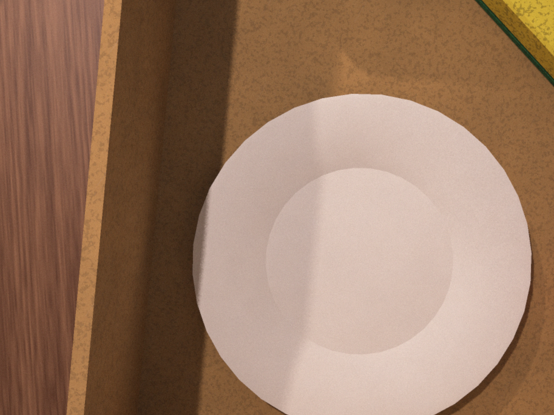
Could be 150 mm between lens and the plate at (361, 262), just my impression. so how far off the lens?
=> About 374 mm from the camera.
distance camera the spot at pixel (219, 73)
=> Roughly 375 mm from the viewpoint.
